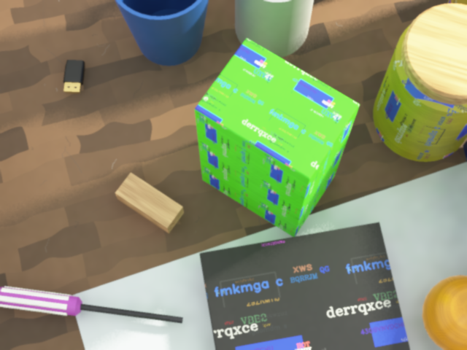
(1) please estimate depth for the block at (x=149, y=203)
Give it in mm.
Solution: 707 mm
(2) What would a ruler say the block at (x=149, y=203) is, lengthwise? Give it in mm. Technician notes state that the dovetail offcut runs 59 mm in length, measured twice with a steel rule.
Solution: 57 mm
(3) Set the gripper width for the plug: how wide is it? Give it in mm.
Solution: 17 mm
